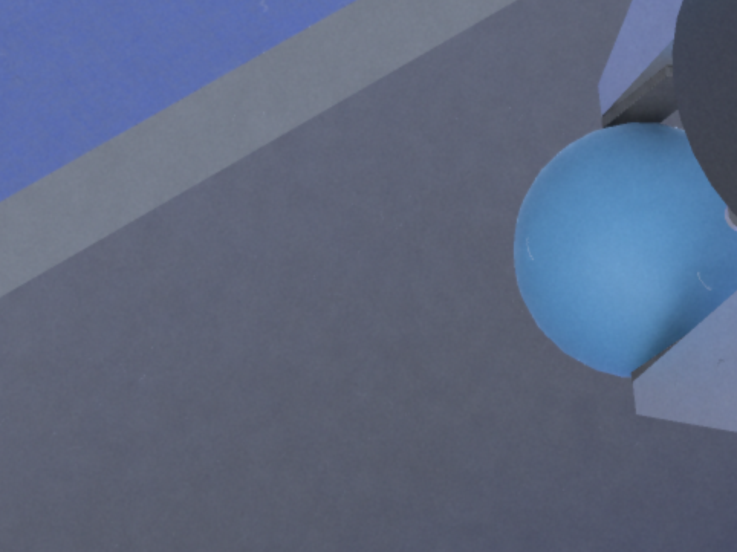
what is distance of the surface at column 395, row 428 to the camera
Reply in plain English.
I'd estimate 101.5 cm.
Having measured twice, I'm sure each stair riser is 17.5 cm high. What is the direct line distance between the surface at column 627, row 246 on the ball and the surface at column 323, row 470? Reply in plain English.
I get 31.6 cm.
